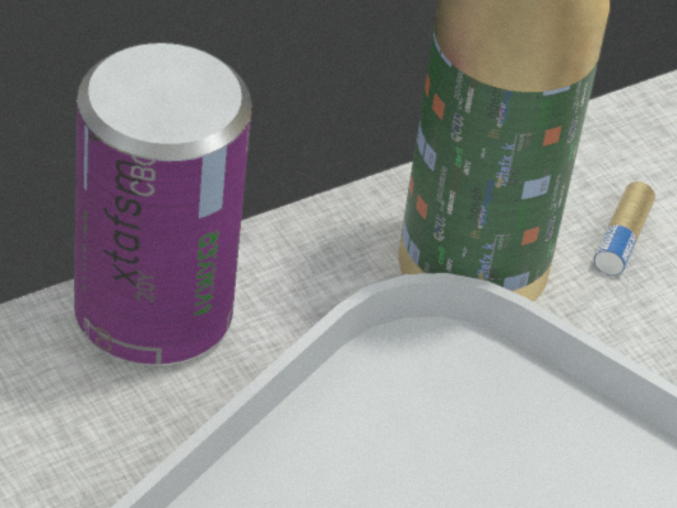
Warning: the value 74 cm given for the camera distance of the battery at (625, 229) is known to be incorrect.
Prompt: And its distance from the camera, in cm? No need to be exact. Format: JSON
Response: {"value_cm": 99}

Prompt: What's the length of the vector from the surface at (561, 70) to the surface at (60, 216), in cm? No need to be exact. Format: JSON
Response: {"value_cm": 151}

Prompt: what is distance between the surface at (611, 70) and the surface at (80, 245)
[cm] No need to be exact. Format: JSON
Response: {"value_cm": 176}

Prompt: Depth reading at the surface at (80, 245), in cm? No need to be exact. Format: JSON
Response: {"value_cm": 89}

